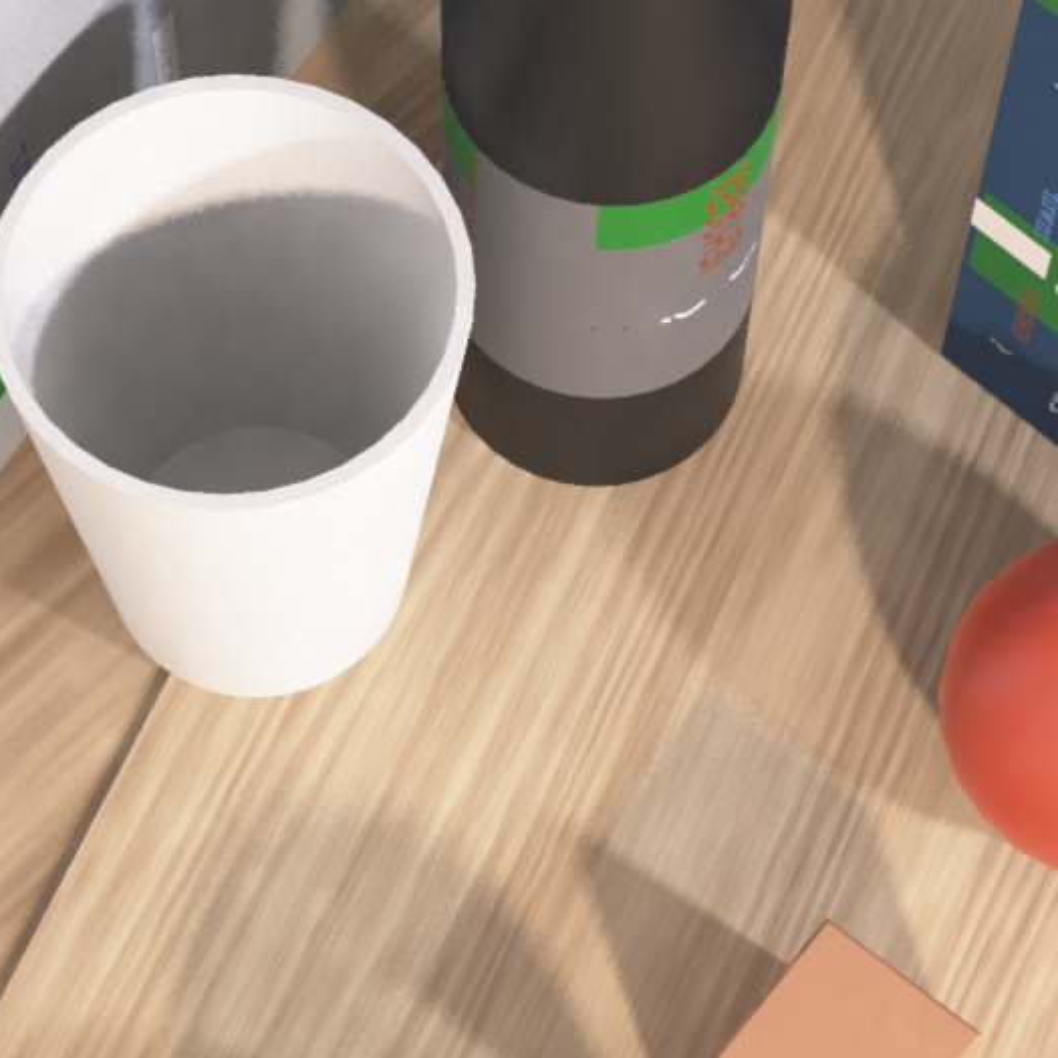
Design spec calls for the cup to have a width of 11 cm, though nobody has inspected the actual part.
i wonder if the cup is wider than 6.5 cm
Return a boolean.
True

